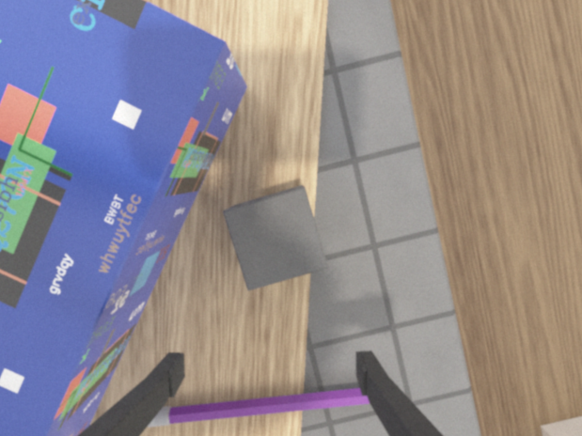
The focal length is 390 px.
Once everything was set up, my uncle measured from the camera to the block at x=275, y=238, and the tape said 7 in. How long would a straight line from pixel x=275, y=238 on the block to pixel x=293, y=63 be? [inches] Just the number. 3.8
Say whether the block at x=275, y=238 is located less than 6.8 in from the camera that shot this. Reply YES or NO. NO
